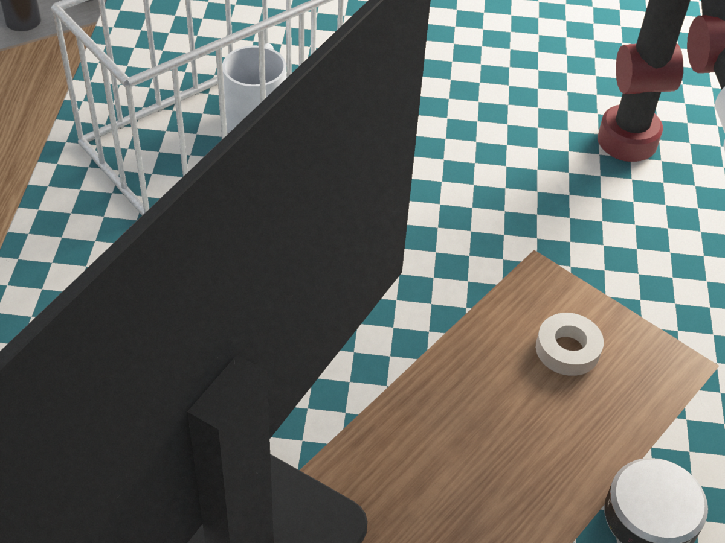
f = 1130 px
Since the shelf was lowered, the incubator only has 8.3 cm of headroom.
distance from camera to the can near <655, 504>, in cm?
98.3

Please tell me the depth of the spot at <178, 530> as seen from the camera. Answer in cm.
81.7

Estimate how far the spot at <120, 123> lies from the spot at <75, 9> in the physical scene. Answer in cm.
163.4

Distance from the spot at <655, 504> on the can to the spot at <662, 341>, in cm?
21.4

